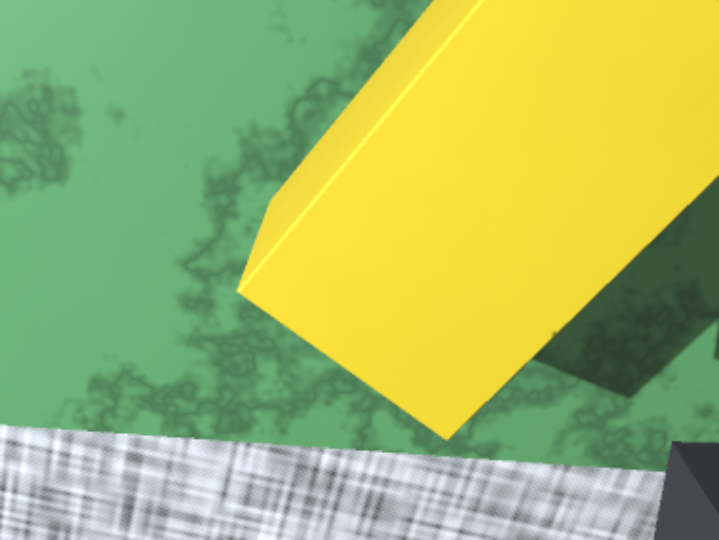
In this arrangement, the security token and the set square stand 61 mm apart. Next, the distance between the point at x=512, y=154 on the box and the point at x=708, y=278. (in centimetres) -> 14.9
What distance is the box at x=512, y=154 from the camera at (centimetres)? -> 20.4
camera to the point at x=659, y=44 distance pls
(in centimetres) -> 19.1
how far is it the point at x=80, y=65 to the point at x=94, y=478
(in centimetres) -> 19.1
